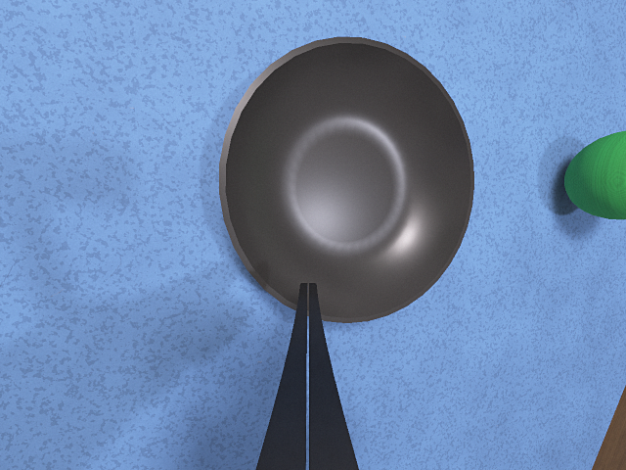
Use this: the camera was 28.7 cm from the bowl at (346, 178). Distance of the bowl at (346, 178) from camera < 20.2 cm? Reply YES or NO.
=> NO
